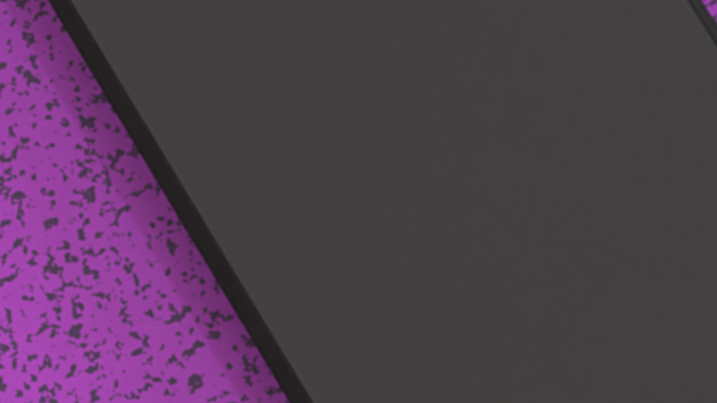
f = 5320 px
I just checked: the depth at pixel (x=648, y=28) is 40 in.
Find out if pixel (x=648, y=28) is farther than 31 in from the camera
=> yes
